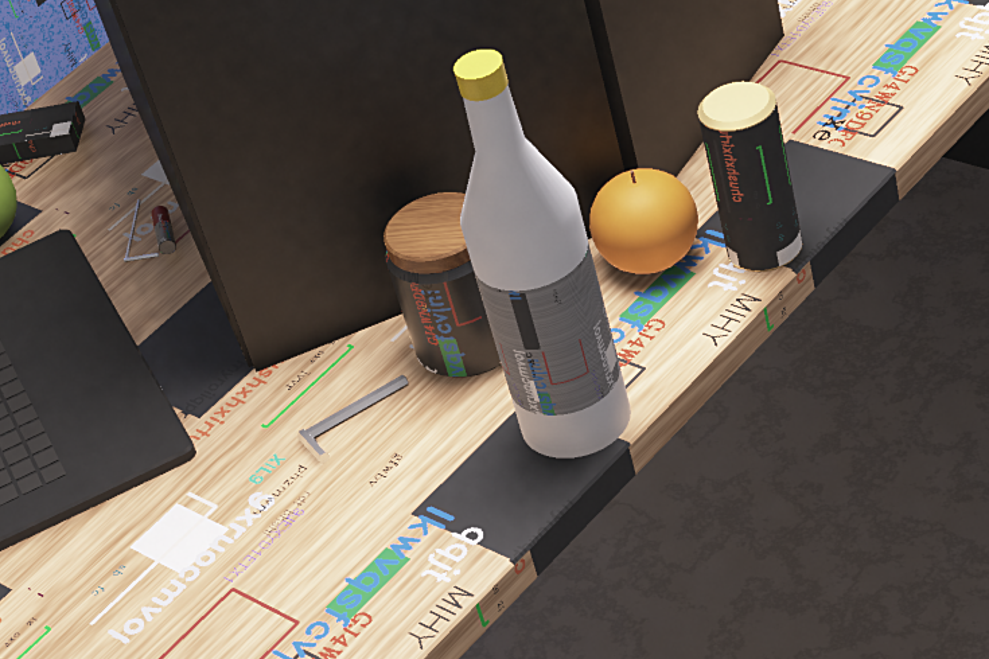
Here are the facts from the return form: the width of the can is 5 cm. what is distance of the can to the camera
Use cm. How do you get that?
True size = 5.0 cm (from the question)
Opposite edges: (714, 184), (787, 169)
Apparent size = √((787 - 714)² + (184 - 169)²) = 75 px
Focal length ≈ 2490 px
Distance from the camera = focal length · true size / apparent size = 2490 · 5.0 / 75 = 166.0 cm
